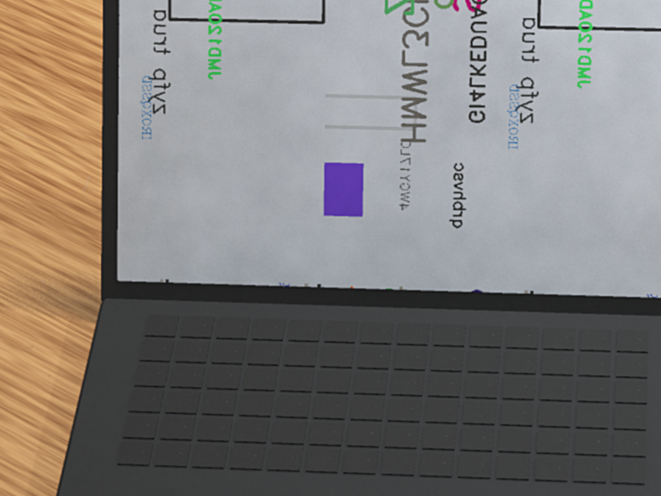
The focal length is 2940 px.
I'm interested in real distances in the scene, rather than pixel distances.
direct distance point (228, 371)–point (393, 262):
0.4ft
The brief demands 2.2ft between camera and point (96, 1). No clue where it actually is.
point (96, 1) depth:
5.9ft
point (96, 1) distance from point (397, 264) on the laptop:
1.1ft
